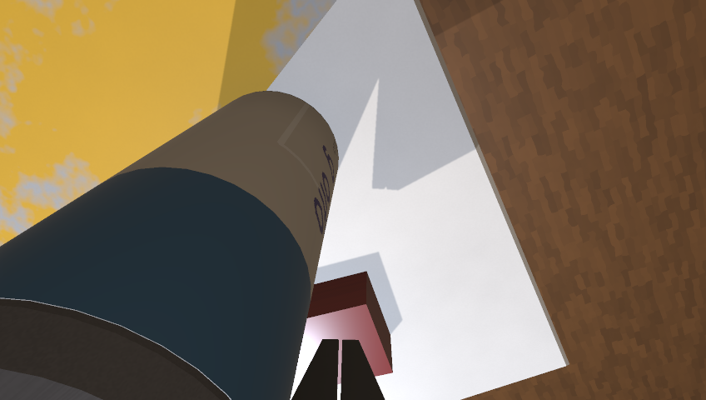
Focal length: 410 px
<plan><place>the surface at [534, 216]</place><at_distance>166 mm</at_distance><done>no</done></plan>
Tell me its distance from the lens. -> Somewhere near 899 mm.
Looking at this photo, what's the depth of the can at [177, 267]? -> 53 mm from the camera.
